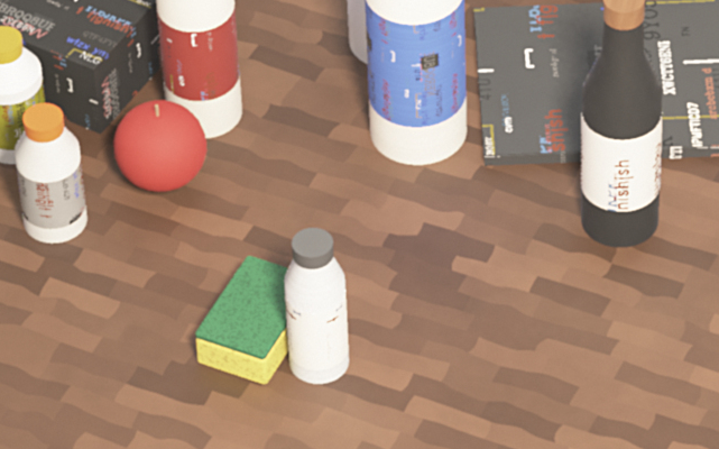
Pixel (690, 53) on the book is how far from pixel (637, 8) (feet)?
1
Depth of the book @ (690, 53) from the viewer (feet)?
10.7
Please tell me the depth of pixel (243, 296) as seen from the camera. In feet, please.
10.1
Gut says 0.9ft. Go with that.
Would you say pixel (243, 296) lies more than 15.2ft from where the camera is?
Nope
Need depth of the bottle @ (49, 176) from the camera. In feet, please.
10.2
